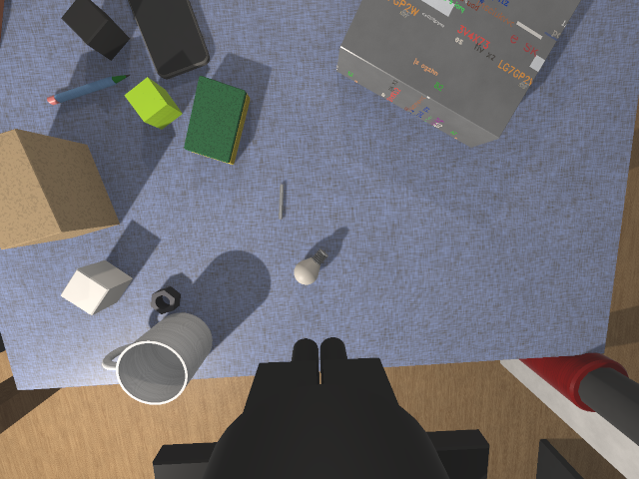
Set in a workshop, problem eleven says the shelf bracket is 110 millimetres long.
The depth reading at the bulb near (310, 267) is 340 millimetres.
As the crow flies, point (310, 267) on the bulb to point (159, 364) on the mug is 268 millimetres.
